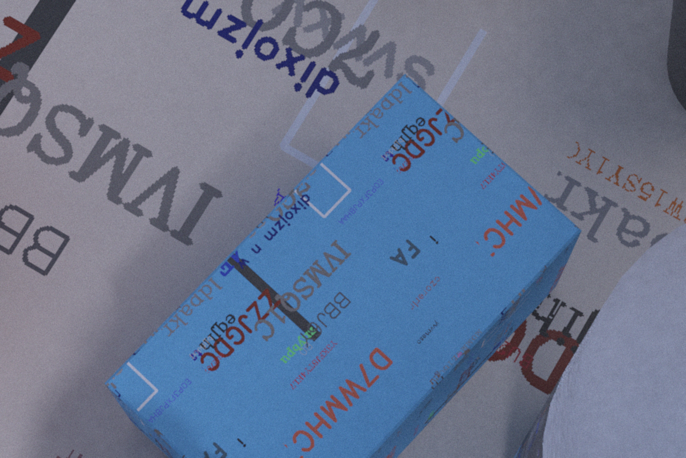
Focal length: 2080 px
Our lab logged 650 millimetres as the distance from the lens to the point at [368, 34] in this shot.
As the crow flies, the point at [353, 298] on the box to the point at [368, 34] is 124 millimetres.
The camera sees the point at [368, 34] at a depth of 650 millimetres.
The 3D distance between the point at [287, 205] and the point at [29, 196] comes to 112 millimetres.
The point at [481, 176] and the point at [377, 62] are 97 millimetres apart.
